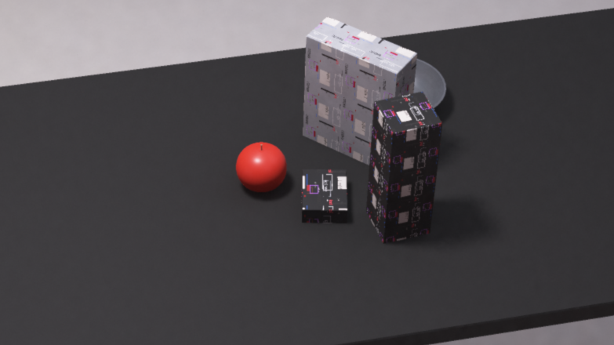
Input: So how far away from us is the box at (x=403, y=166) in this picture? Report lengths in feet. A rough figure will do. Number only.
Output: 7
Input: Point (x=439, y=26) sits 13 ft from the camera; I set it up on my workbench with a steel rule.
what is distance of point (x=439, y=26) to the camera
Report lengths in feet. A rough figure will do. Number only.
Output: 13
